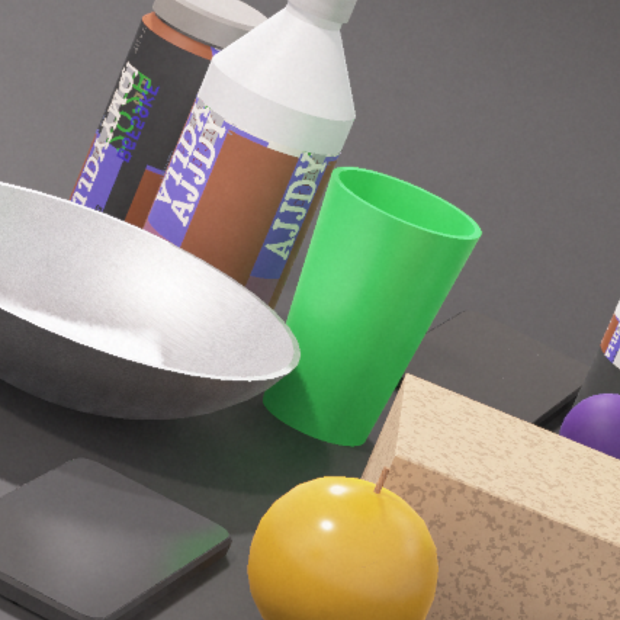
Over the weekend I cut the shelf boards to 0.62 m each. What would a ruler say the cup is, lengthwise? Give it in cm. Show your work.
Depth ≈ 157.6 cm
Edges: (327, 440), (412, 185)
Span in the image = sqrt((412 - 327)^2 + (440 - 185)^2) = 269 px
Focal length ≈ 3610 px
True span = depth * span in the image / focal length = 157.6 * 269 / 3610 = 11.7 cm
